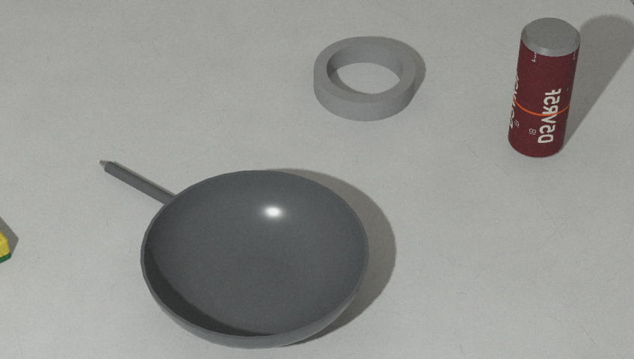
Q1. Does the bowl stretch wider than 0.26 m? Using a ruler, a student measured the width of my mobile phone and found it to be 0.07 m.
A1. nope

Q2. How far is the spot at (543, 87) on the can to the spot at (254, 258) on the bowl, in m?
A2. 0.3 m

